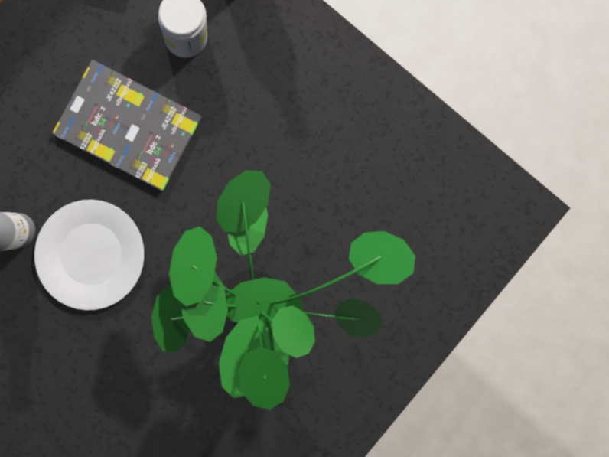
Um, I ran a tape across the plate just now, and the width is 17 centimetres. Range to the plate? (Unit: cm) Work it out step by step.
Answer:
Real size ≈ 17.0 cm, as given
Edge pixels: (41, 230), (137, 278)
Size in pixels = √((137 - 41)² + (278 - 230)²) = 107 px
Focal length ≈ 710 px
Distance = focal length × real size / size in pixels = 710 × 17.0 / 107 = 112.8 cm
